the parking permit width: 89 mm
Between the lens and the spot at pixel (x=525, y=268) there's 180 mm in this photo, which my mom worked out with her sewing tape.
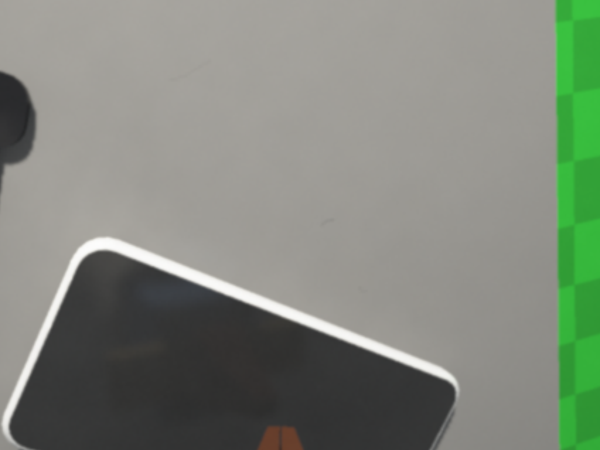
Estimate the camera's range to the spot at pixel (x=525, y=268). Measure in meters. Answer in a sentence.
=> The depth of the spot at pixel (x=525, y=268) is 0.18 meters.
